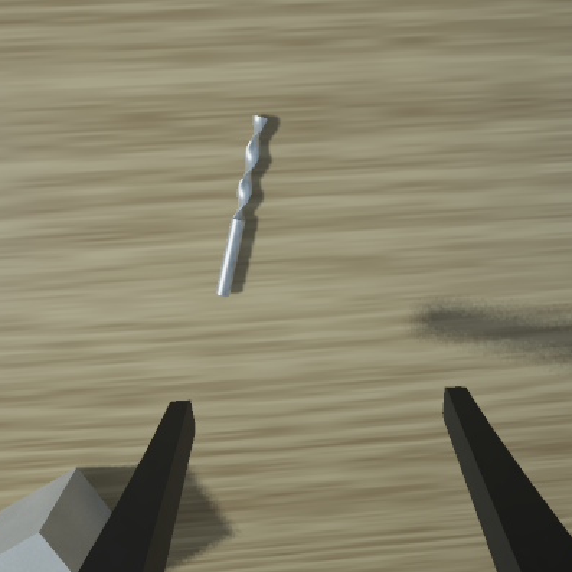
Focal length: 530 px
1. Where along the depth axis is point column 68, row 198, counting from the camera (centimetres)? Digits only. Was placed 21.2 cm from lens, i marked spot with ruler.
21.2
